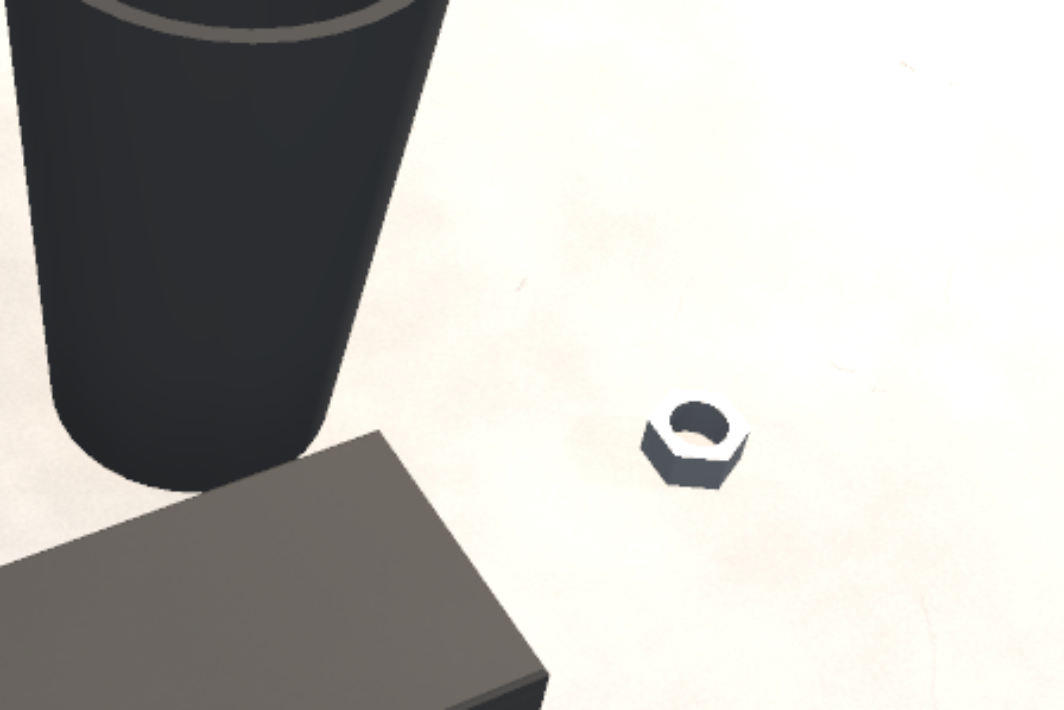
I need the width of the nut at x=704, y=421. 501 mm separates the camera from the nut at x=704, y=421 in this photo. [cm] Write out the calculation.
Distance ≈ 50.1 cm (as stated)
Endpoints: (647, 422), (739, 453)
Apparent size = sqrt((739 - 647)^2 + (453 - 422)^2) = 97 px
Focal length ≈ 2670 px
Actual size = distance * apparent size / focal length = 50.1 * 97 / 2670 = 1.8 cm
